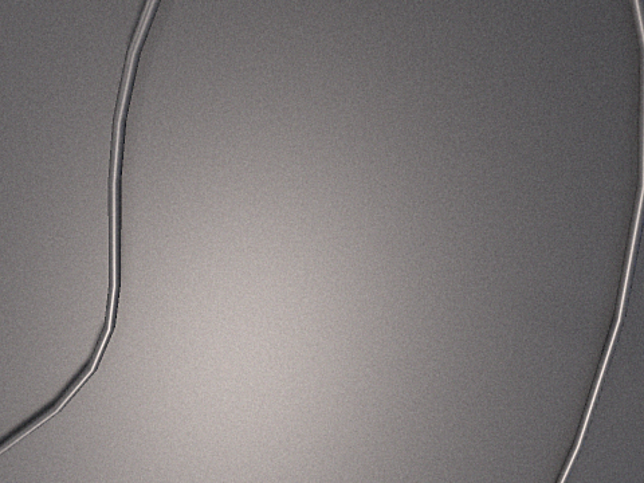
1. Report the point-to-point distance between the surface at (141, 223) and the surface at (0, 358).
Approximately 0.067 meters.
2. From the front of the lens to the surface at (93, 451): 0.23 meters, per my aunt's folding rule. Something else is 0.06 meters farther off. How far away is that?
0.29 meters.
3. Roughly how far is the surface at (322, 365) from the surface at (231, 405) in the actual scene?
Approximately 0.032 meters.
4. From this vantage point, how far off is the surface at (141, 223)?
Approximately 0.184 meters.
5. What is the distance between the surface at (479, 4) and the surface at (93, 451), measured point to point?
Approximately 0.173 meters.
